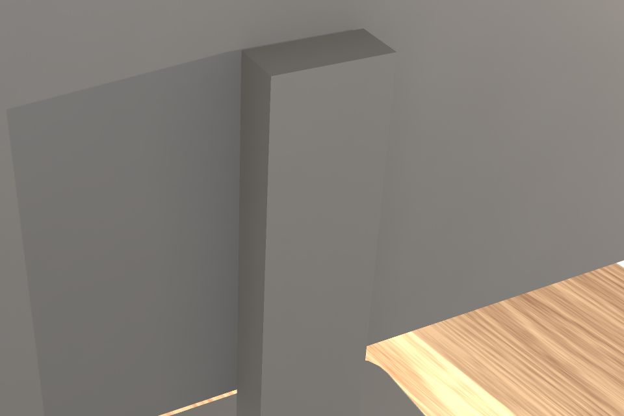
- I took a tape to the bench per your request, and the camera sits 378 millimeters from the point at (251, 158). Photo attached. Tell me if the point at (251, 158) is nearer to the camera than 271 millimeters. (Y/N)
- N
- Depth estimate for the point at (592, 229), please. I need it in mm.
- 524 millimeters
